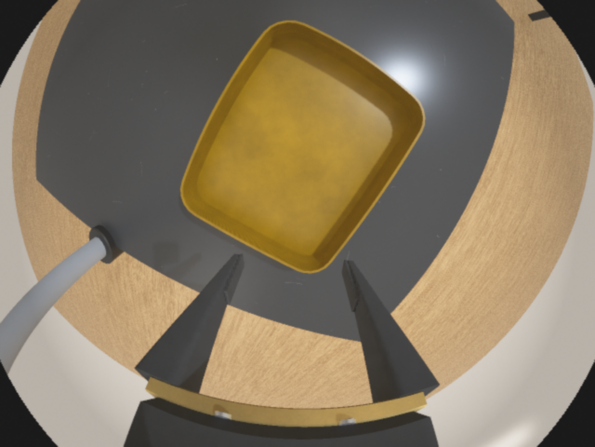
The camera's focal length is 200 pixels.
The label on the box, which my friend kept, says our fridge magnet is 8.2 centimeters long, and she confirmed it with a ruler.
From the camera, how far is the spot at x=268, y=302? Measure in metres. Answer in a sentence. Relative to the camera, the spot at x=268, y=302 sits at a depth of 0.352 metres.
